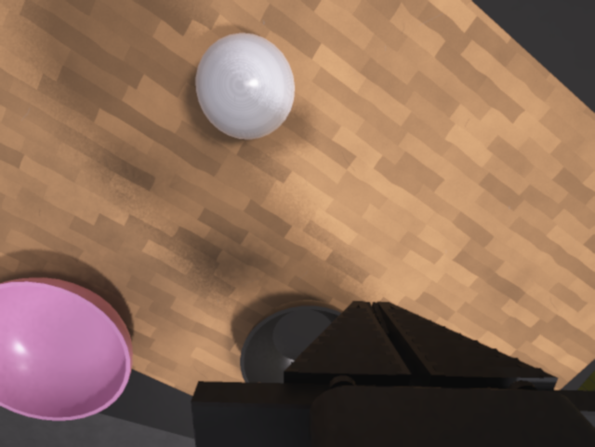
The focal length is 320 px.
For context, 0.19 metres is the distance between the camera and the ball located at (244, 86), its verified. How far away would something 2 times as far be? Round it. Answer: 0.38 metres.
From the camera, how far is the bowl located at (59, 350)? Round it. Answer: 0.31 metres.
